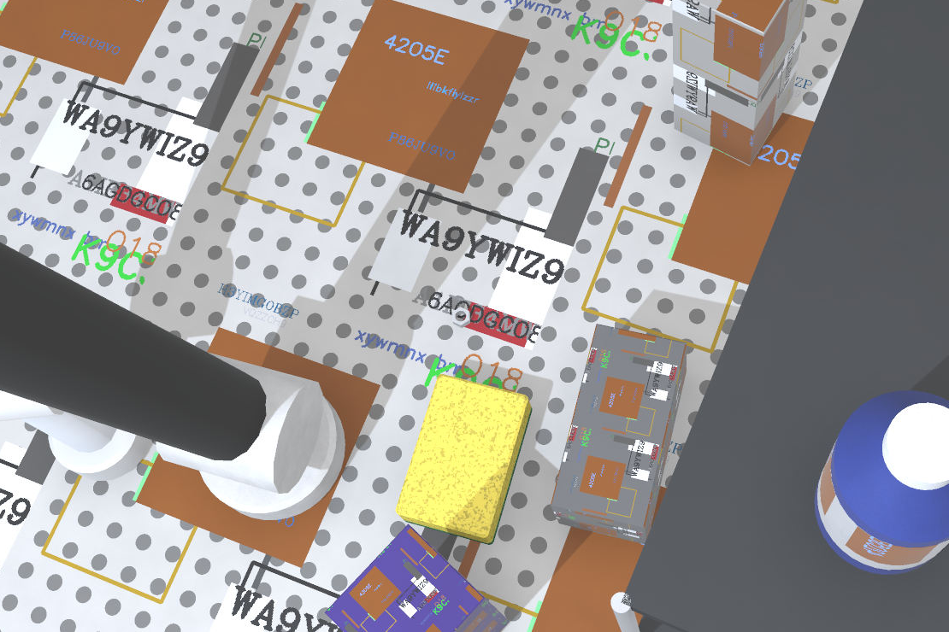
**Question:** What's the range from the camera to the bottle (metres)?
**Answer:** approx. 0.509 m

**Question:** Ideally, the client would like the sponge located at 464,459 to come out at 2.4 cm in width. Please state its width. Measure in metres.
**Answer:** approx. 0.072 m

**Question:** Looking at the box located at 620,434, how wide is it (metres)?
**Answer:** approx. 0.066 m

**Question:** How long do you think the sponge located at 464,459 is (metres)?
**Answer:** approx. 0.107 m

